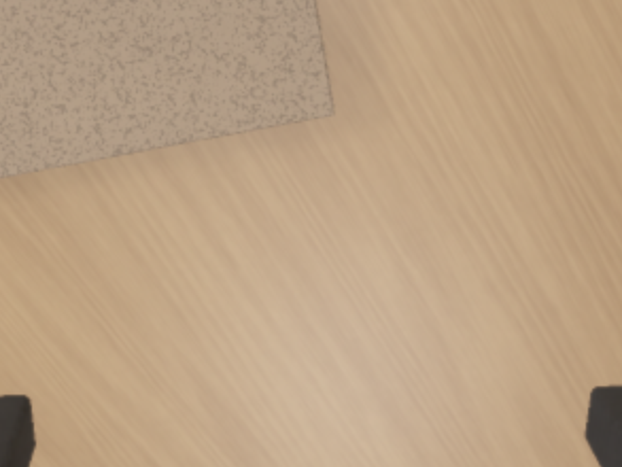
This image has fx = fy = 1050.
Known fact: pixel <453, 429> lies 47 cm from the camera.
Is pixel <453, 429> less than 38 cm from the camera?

Nope.

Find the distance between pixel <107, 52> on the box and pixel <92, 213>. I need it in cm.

Approx. 8 cm.

